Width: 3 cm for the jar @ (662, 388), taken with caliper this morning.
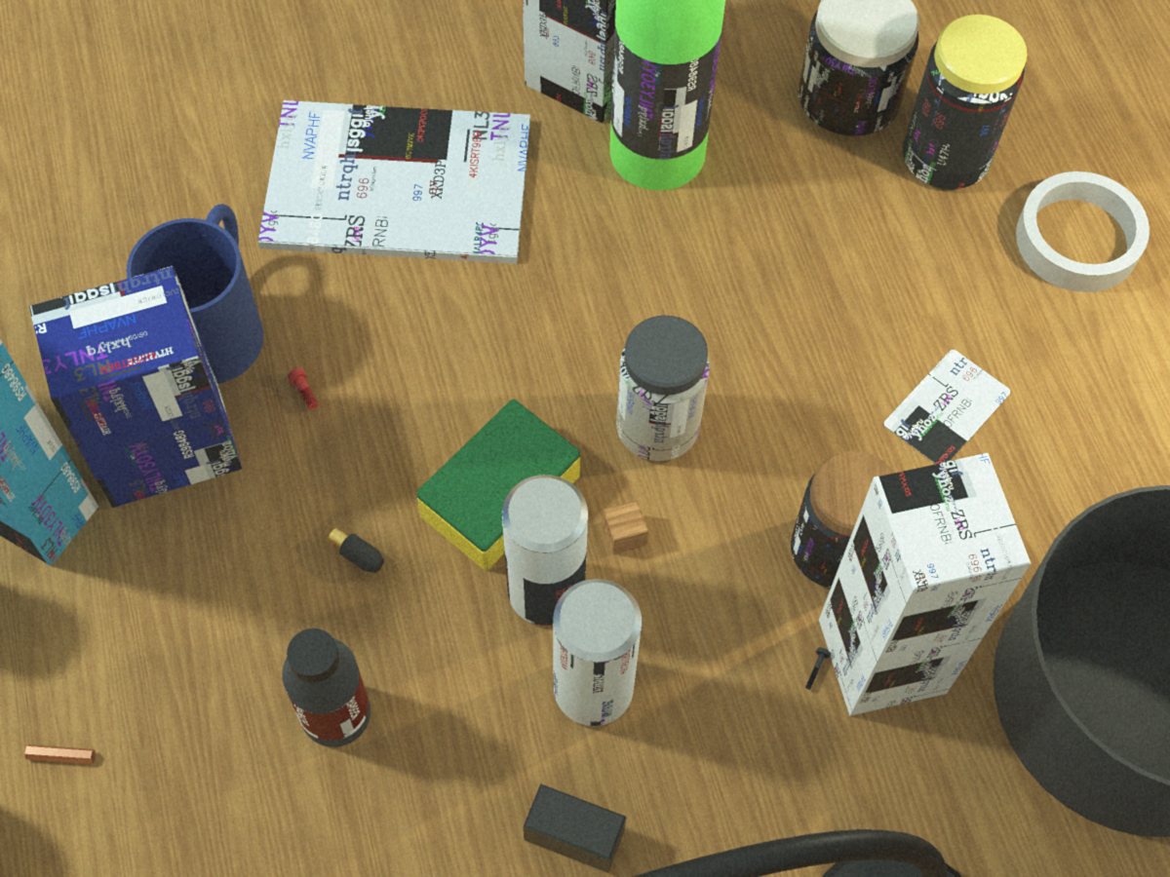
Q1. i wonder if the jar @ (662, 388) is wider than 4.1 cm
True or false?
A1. false

